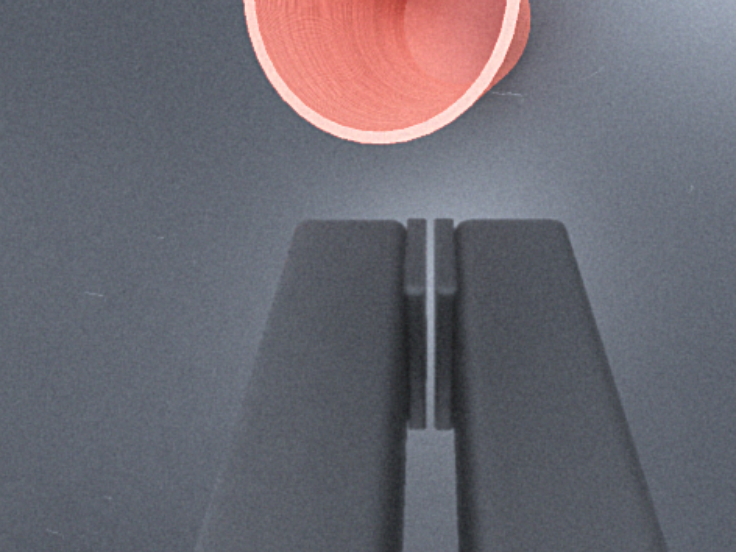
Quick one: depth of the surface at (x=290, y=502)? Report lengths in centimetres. 4.9 cm
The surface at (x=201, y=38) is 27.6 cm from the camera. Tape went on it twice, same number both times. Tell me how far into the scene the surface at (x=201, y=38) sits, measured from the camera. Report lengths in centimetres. 27.6 cm
